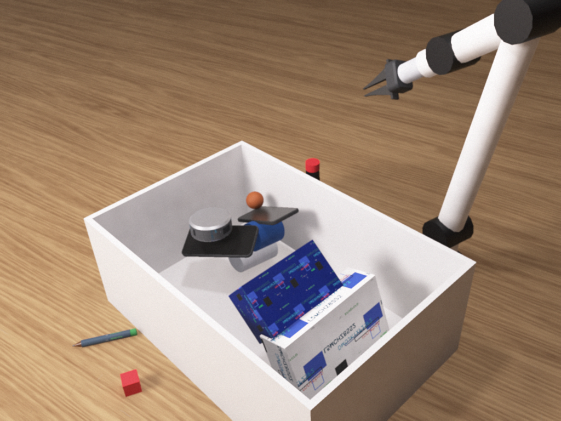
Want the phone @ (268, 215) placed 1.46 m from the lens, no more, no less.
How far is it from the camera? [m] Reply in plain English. Approximately 1.231 m.
